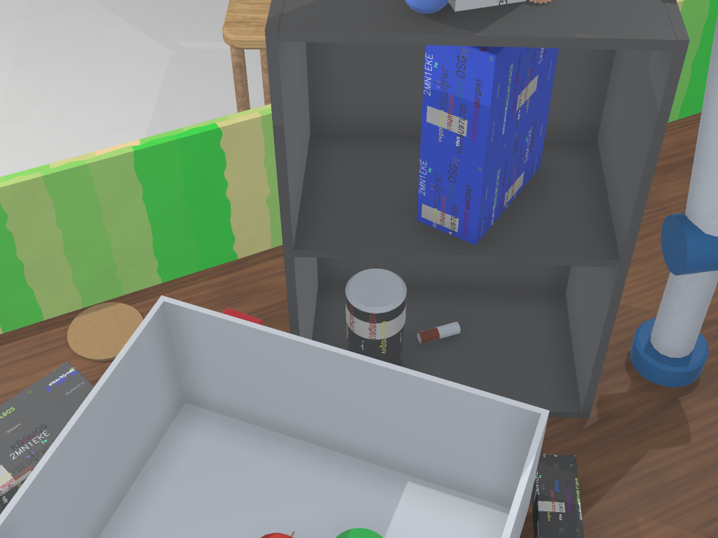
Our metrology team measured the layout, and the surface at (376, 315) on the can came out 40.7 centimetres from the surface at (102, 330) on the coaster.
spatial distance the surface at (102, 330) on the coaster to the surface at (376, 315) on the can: 40.7 centimetres
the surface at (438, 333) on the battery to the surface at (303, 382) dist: 25.1 centimetres
